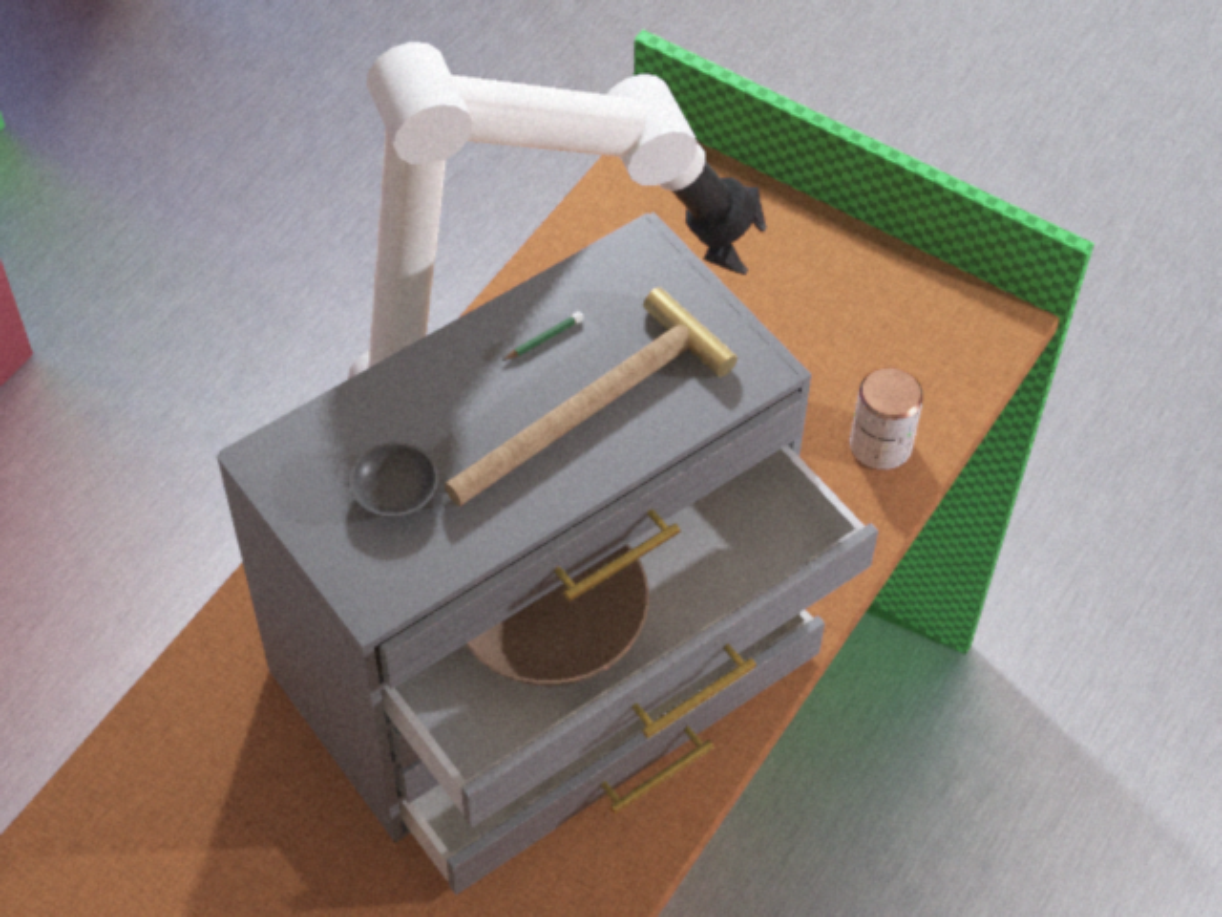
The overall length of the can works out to 0.12 m.
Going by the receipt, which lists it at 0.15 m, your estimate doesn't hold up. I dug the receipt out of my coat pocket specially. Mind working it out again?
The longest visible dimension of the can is 0.15 m.
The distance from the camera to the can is 3.07 m.
